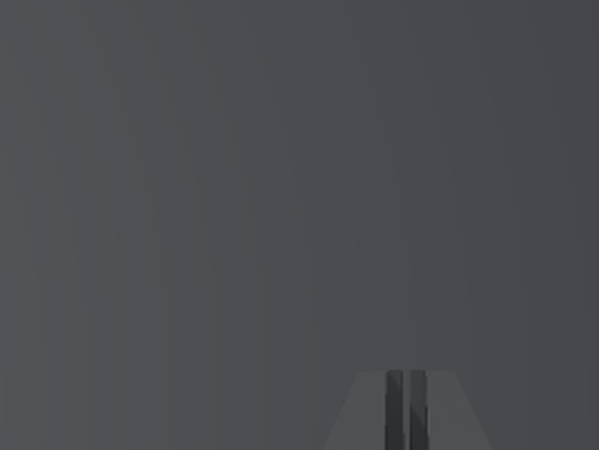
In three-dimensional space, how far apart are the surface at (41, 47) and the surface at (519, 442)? Approximately 0.133 m.
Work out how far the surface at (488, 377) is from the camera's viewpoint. I'd say 0.22 m.
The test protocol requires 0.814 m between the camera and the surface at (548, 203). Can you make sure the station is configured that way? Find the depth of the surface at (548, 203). 0.223 m from the camera.
